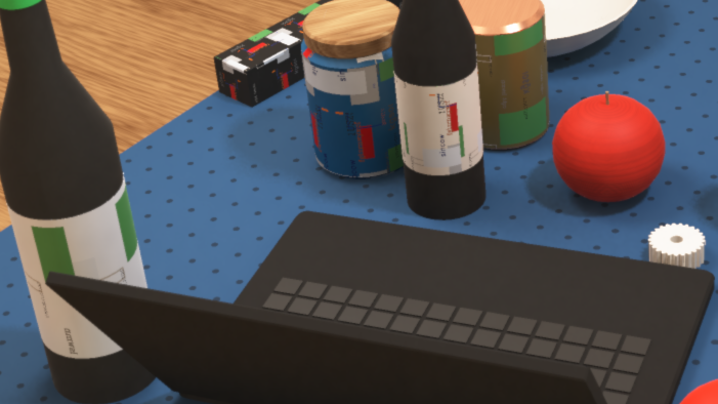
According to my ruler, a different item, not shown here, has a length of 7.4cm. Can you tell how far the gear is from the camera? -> 113.8cm
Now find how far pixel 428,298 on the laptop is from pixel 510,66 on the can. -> 21.9cm
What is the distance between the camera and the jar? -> 123.4cm
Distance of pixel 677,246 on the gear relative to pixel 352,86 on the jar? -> 26.7cm
